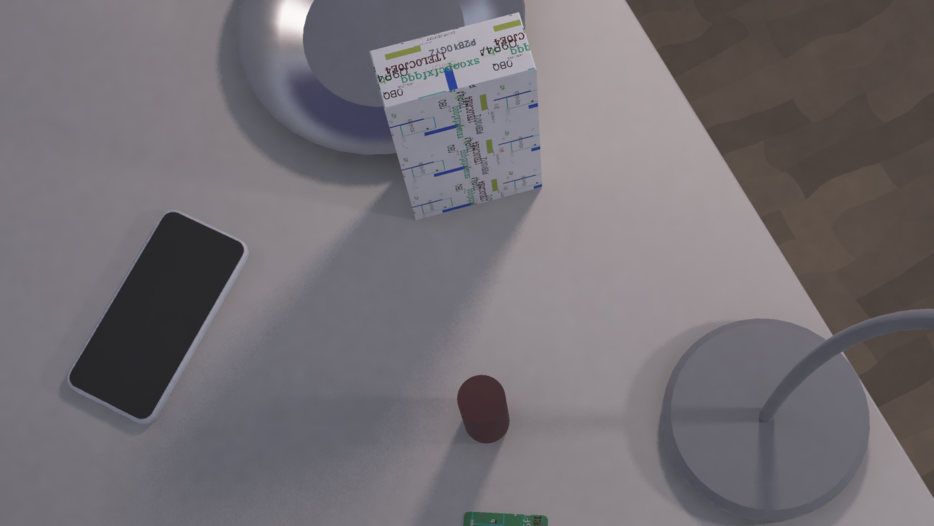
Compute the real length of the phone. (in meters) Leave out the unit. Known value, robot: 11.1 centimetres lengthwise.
0.111
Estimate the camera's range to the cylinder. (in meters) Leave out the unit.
0.706
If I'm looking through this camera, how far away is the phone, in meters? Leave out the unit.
0.778
